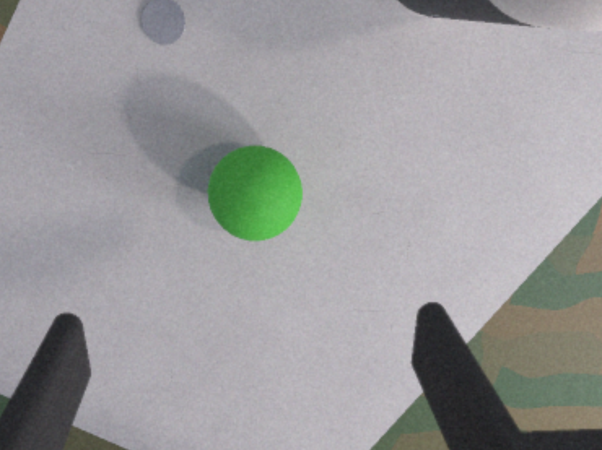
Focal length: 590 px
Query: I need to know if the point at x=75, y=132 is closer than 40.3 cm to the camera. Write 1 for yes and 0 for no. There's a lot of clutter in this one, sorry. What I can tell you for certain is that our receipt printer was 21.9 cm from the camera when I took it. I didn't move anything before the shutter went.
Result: 1
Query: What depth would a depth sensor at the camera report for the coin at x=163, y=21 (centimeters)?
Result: 25.7
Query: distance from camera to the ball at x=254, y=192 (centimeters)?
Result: 24.7
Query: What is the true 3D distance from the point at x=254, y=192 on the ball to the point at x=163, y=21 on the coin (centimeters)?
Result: 8.3
